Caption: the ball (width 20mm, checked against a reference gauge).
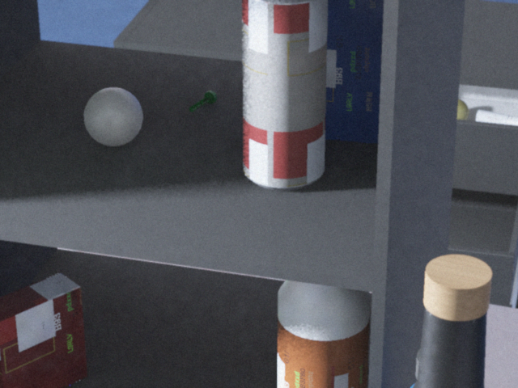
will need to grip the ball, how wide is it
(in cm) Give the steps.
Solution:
Actual span = 2.0 cm (given)
So the width is 2.0 cm.
